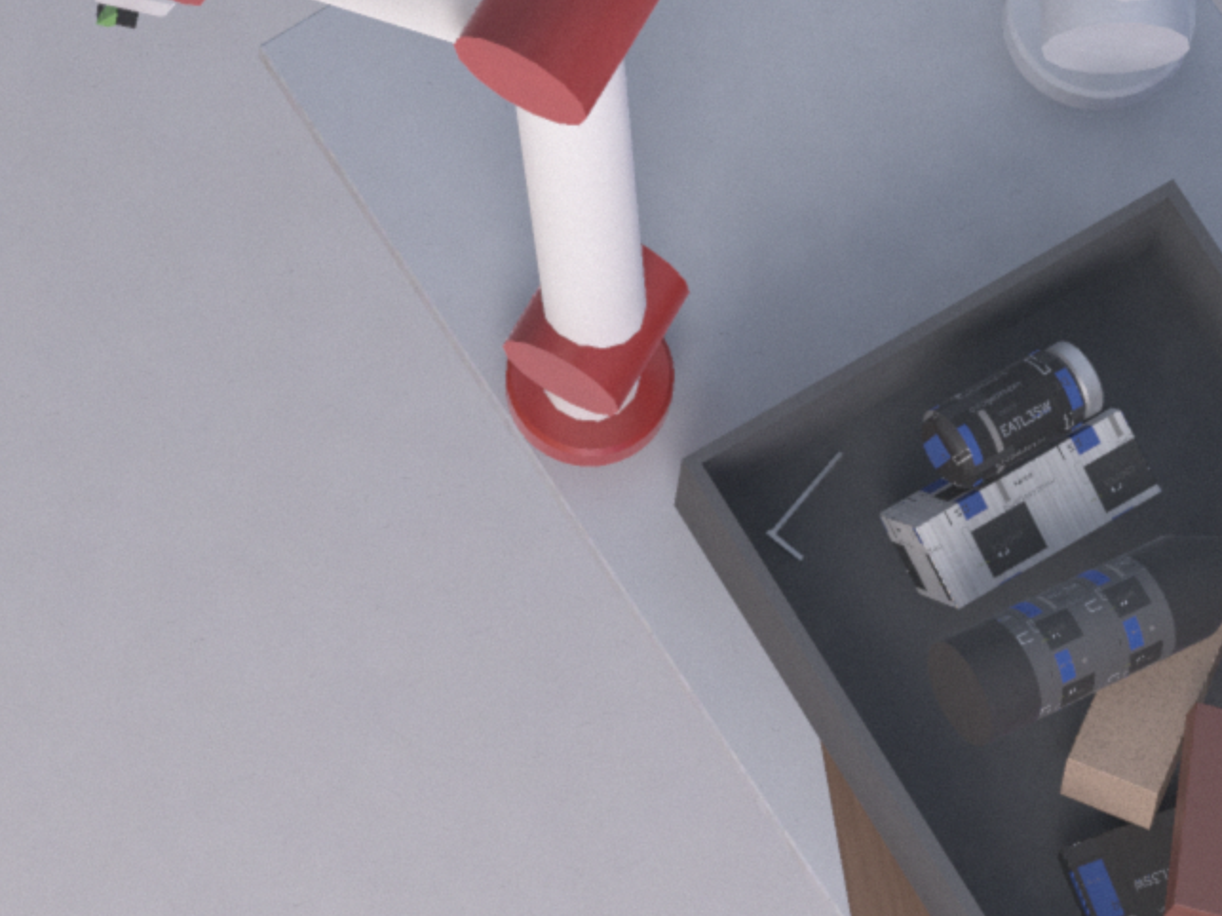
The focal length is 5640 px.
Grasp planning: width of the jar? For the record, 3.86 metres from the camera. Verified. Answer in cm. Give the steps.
Depth = 386.0 cm (from the question)
Edge pixels: (991, 377), (1033, 452)
Apparent span = sqrt((1033 - 991)^2 + (452 - 377)^2) = 86 px
Real span = depth * apparent span / focal length = 386.0 * 86 / 5640 = 5.9 cm
